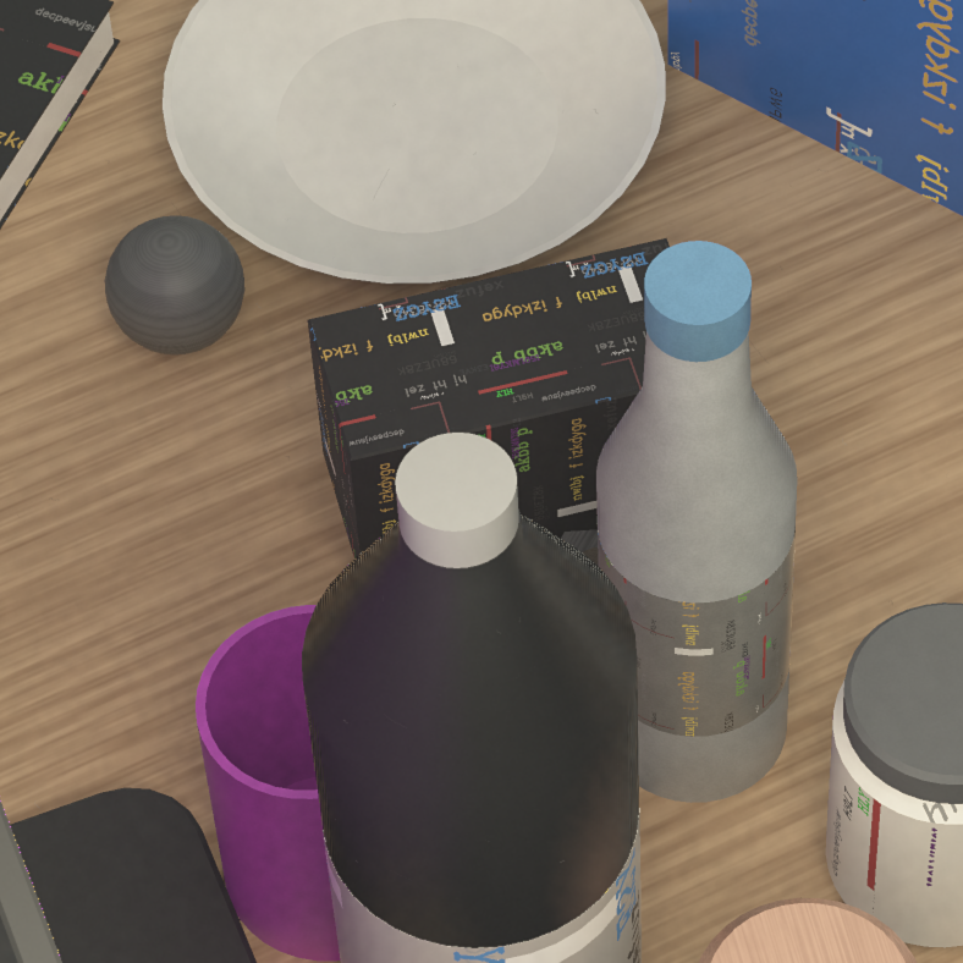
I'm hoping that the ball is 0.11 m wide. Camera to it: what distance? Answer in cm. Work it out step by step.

Physical size ≈ 4.7 cm
Opposite edges: (105, 285), (243, 285)
Apparent size = 243 - 105 = 138 px
Focal length ≈ 4120 px
Depth = focal length × physical size / apparent size = 4120 × 4.7 / 138 = 140.3 cm
